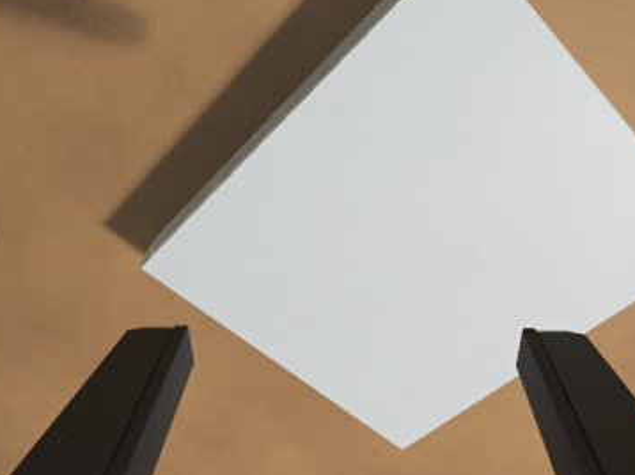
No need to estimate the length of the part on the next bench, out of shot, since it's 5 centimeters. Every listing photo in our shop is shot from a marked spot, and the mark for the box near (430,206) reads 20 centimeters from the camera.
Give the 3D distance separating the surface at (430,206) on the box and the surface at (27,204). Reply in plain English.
Straight line: 16.6 centimeters.
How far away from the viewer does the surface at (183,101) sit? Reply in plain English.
It's 21 centimeters away.
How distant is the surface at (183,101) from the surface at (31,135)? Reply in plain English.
I get 6.3 centimeters.
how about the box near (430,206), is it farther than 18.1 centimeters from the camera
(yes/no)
Yes
